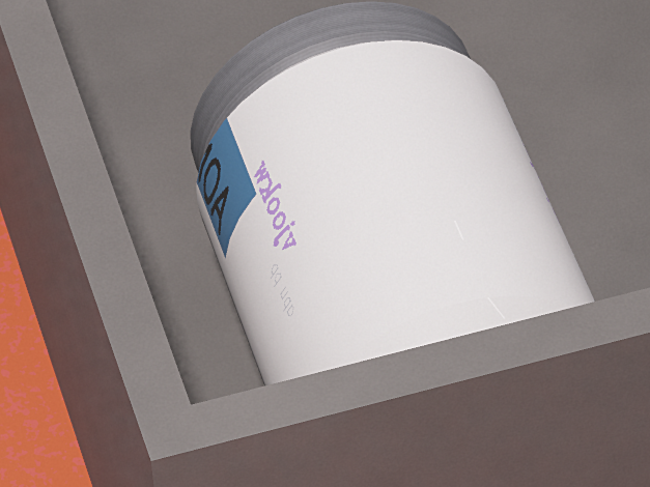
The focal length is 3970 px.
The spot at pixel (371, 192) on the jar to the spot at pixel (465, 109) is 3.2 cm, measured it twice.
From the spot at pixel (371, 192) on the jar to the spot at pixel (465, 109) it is 3.2 cm.
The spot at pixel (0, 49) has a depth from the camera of 75.8 cm.
